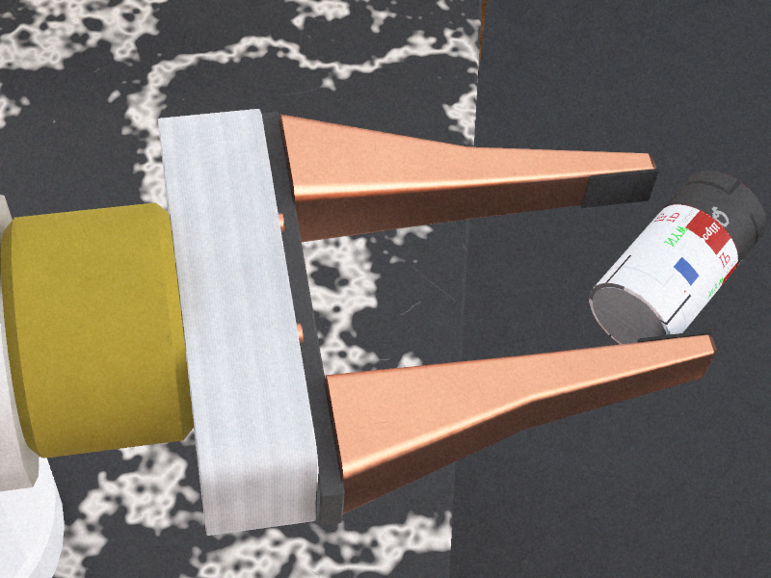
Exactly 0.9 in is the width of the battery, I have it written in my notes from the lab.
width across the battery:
0.9 in
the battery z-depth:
14.3 in
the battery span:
2 in
